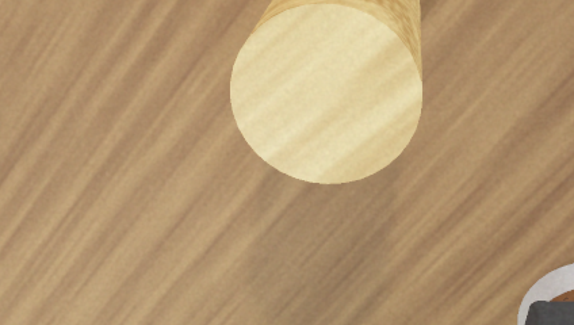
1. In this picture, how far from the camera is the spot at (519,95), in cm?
Around 27.4 centimetres.
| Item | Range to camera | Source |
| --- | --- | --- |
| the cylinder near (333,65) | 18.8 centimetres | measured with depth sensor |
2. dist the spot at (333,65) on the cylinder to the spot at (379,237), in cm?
It comes to 12.9 centimetres.
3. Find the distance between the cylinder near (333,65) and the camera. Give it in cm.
18.8 centimetres, going by the figure you gave.
